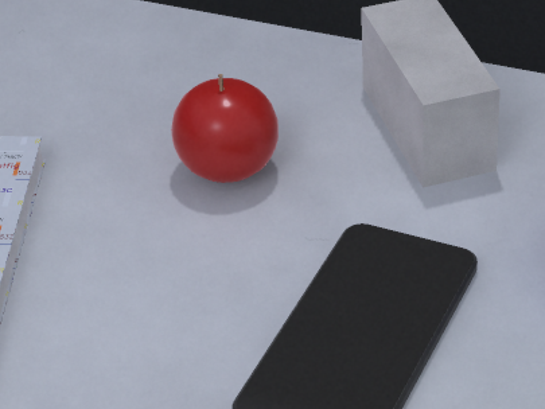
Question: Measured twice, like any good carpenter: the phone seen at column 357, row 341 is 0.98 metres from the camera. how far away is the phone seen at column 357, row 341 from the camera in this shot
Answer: 0.98 metres

